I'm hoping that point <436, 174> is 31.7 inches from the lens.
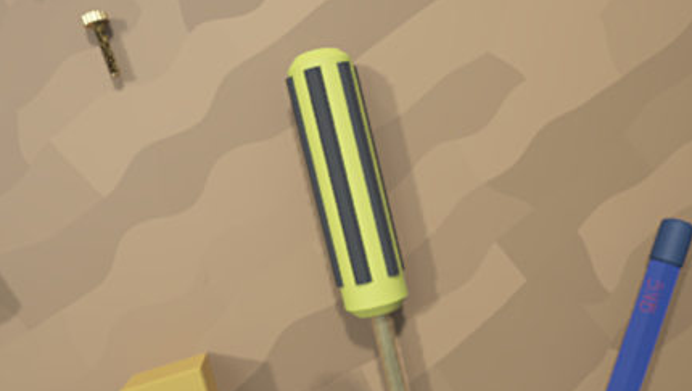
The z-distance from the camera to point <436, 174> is 8.1 inches.
